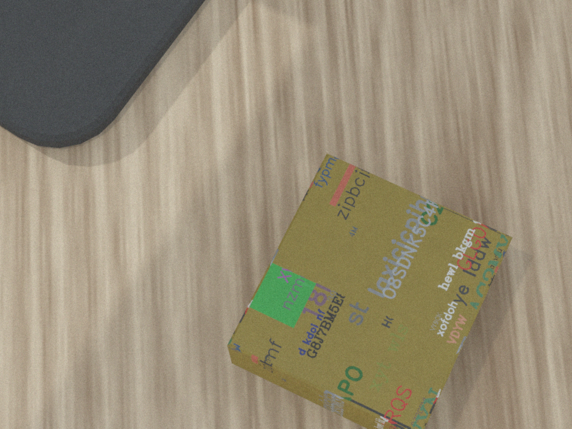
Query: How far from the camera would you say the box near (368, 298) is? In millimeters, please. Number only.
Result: 457
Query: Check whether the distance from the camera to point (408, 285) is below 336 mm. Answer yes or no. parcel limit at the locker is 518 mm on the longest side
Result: No
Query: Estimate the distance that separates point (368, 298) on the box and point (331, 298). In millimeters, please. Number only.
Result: 12
